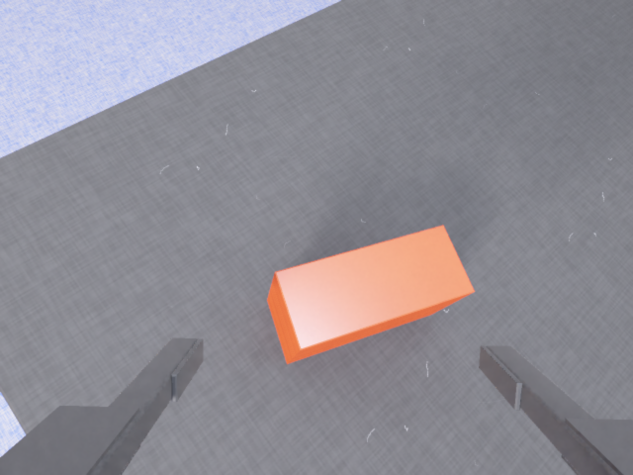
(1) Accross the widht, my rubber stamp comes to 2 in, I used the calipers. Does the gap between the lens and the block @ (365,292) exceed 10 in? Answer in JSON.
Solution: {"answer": false}
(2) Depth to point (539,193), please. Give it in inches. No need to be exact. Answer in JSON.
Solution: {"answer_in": 13}
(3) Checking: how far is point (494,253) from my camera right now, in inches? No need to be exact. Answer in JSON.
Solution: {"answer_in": 12}
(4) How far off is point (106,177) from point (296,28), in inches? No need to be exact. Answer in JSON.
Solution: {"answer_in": 7}
